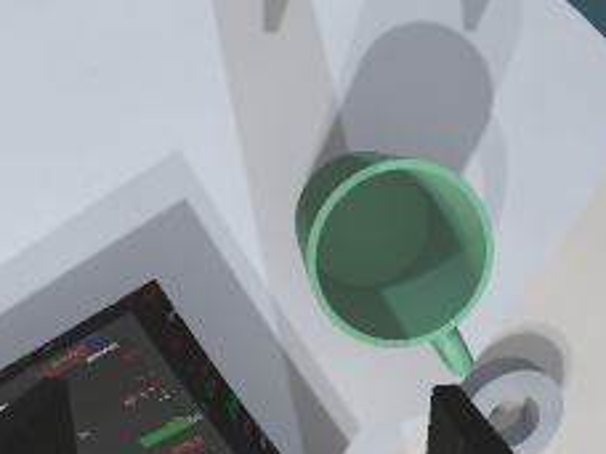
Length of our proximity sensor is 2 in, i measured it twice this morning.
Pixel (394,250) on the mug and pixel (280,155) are 2.8 in apart.
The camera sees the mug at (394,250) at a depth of 10.6 in.
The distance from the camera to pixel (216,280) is 10.6 in.
